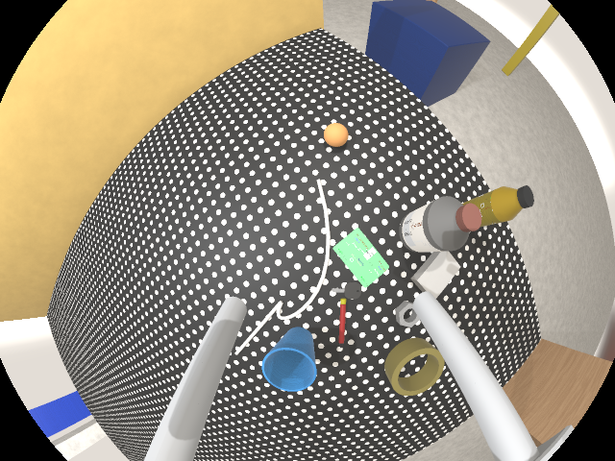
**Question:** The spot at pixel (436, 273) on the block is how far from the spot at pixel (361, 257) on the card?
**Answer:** 12.9 centimeters

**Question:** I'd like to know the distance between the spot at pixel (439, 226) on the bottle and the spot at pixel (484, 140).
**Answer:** 147.4 centimeters

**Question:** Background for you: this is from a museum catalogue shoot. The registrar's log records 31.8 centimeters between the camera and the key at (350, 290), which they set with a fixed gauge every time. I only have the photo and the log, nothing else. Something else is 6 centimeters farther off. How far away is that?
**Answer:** 37.8 centimeters

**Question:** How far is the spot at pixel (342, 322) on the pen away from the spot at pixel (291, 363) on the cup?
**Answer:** 10.5 centimeters

